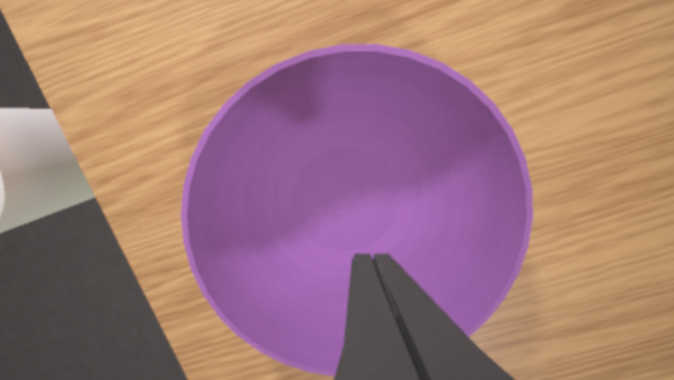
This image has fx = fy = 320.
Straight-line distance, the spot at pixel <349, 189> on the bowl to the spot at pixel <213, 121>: 9.8cm.
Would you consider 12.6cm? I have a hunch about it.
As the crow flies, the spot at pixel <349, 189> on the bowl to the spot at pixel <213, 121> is 9.8cm.
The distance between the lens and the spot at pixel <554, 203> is 22.3cm.
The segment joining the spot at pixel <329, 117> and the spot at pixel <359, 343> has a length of 14.1cm.
